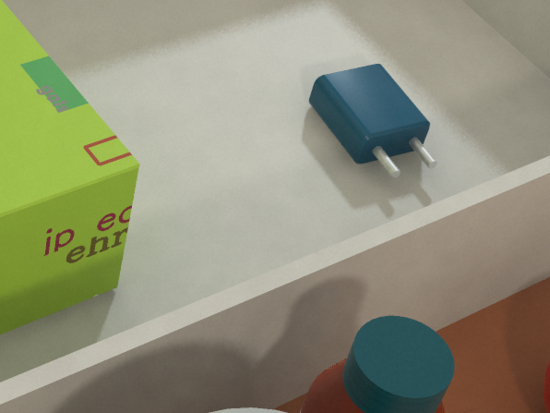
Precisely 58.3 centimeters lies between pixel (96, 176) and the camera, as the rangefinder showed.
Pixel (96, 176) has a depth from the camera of 58.3 centimeters.
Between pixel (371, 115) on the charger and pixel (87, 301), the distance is 19 centimeters.
